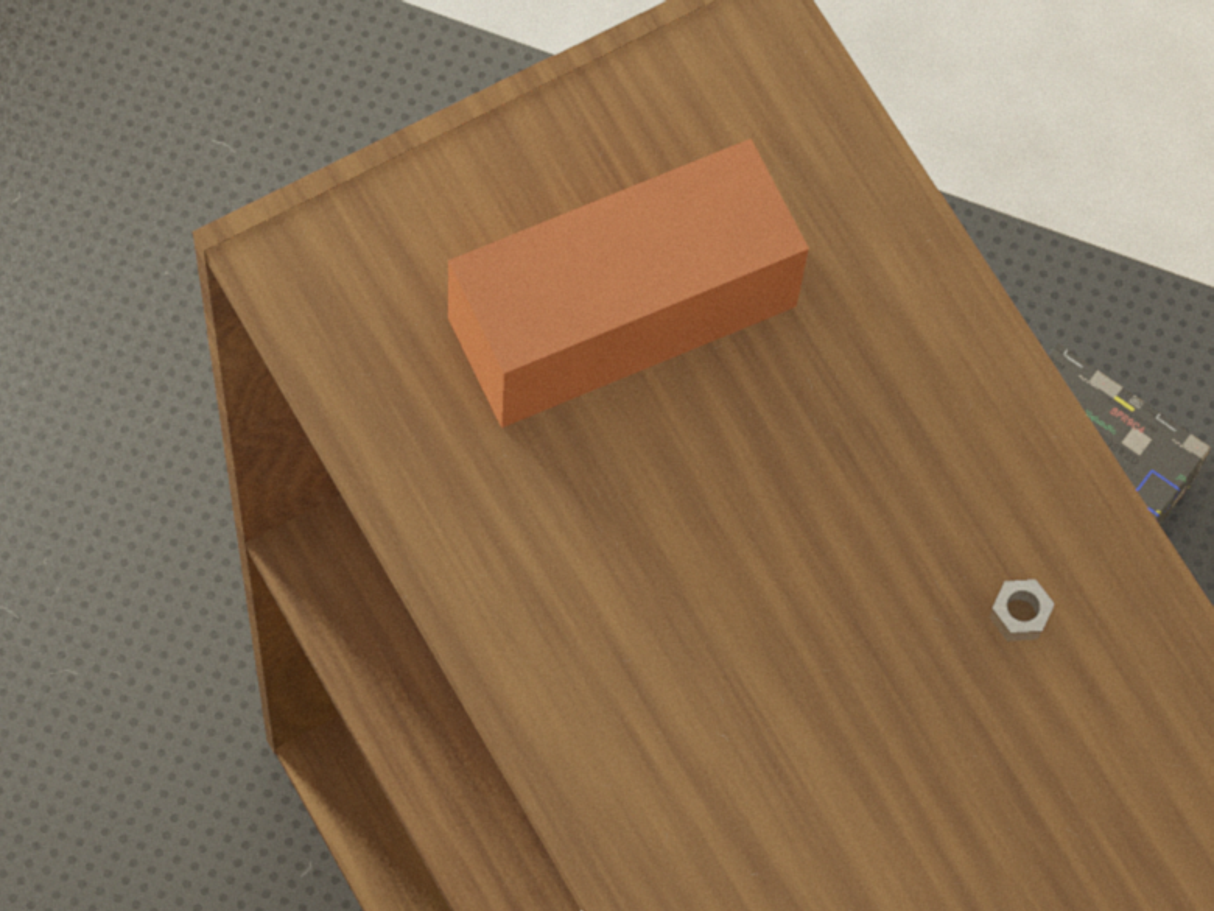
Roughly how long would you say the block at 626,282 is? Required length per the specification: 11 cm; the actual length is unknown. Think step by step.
Distance from the camera ≈ 113.0 cm
Edge pixels: (464, 348), (790, 214)
Span in pixels = √((790 - 464)² + (348 - 214)²) = 352 px
Focal length ≈ 3740 px
Real span = distance from the camera · span in pixels / focal length = 113.0 · 352 / 3740 = 10.6 cm
